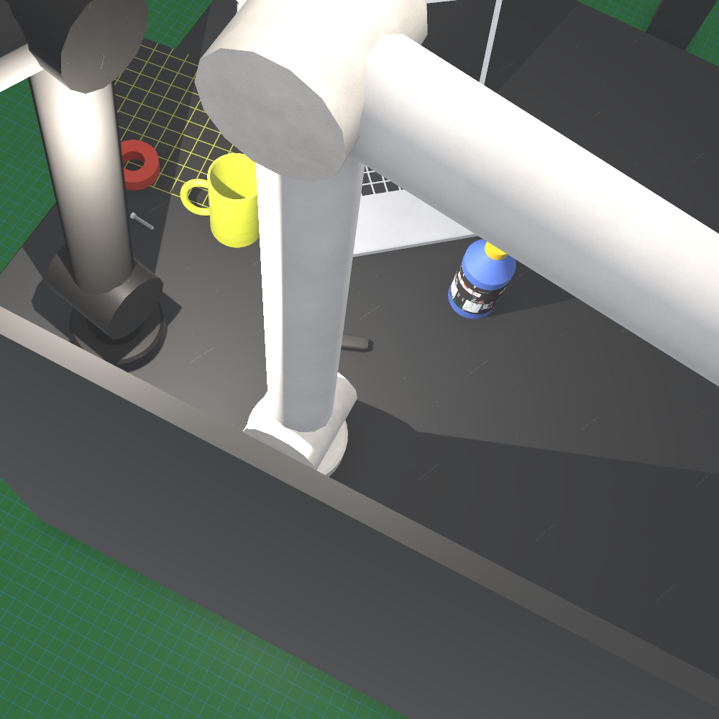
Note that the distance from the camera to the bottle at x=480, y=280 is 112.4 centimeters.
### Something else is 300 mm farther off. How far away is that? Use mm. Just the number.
1424

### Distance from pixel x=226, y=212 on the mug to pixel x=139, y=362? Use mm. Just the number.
218

